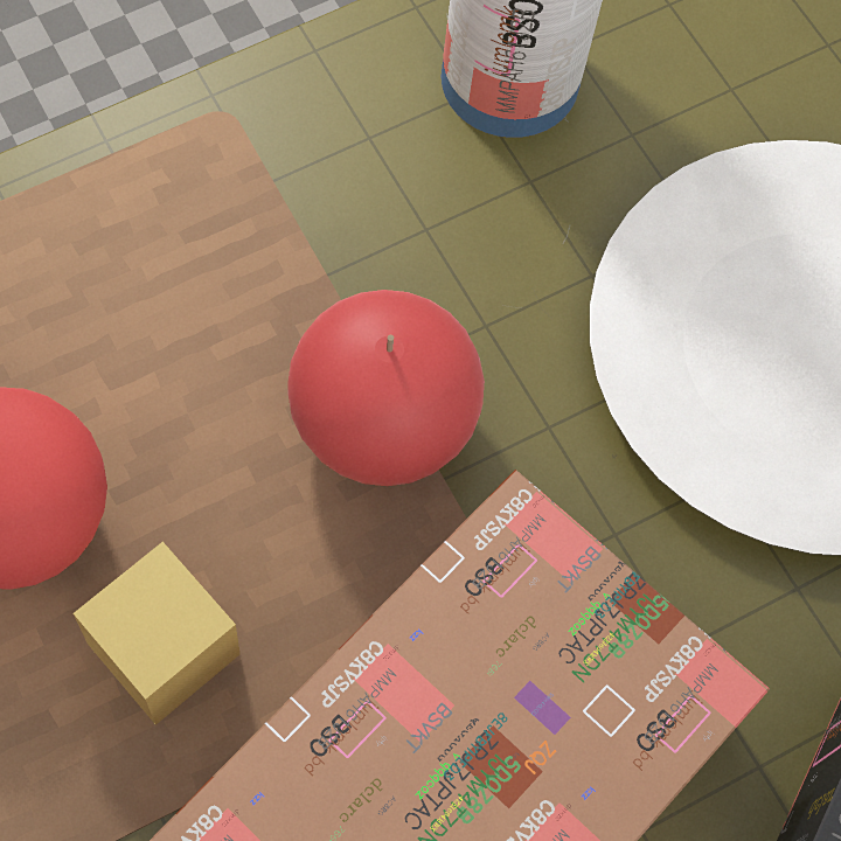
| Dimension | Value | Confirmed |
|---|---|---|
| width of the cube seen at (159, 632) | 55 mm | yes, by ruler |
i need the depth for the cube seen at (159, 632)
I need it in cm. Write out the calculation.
Actual span ≈ 5.5 cm (given)
Opposite edges: (111, 672), (206, 592)
Apparent span = sqrt((206 - 111)^2 + (672 - 592)^2) = 124 px
Focal length ≈ 1660 px
Distance from the camera = focal length * actual span / apparent span = 1660 * 5.5 / 124 = 73.6 cm
